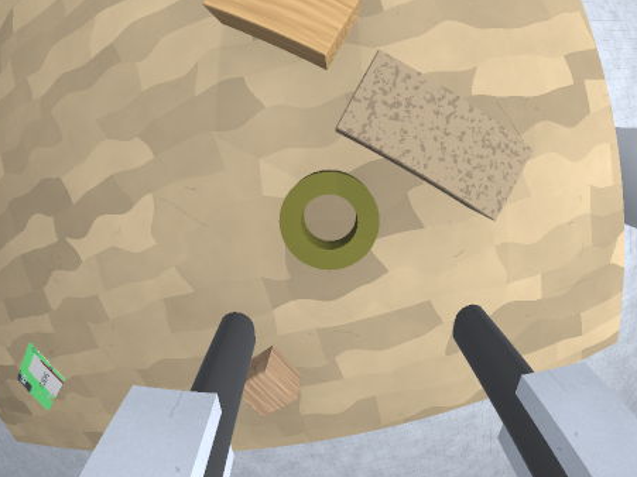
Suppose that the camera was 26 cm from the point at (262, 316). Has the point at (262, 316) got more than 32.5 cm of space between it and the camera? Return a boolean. False
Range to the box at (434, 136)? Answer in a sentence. The box at (434, 136) has a depth from the camera of 17.4 cm.
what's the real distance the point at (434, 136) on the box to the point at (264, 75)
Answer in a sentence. A straight line from the point at (434, 136) on the box to the point at (264, 75) would be 11.8 cm long.
